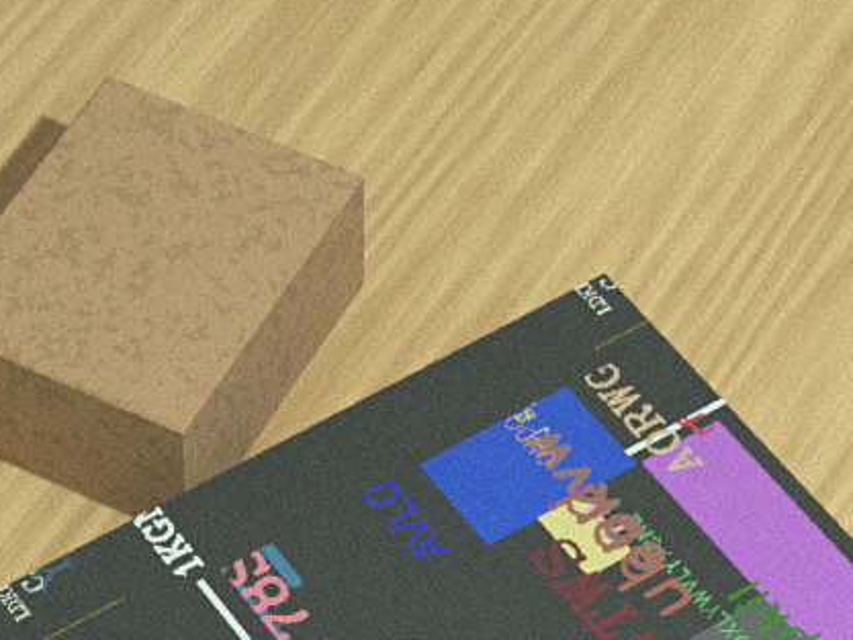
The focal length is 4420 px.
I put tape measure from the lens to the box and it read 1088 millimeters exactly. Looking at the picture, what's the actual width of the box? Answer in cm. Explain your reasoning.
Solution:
Distance ≈ 108.8 cm (as stated)
Opposite edges: (7, 206), (285, 398)
Span in pixels = √((285 − 7)² + (398 − 206)²) = 338 px
Physical span = distance × span in pixels ÷ focal length = 108.8 × 338 ÷ 4420 = 8.3 cm
